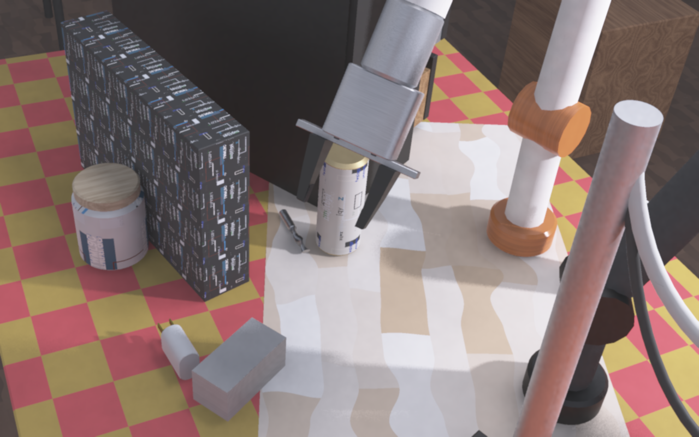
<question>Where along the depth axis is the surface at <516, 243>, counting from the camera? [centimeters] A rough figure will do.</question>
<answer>Around 106 cm.</answer>
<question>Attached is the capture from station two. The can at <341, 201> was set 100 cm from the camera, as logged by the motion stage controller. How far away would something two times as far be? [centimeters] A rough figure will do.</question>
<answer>That would be 200 cm.</answer>
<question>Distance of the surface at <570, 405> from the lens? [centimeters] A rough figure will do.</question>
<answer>Depth: 87 cm.</answer>
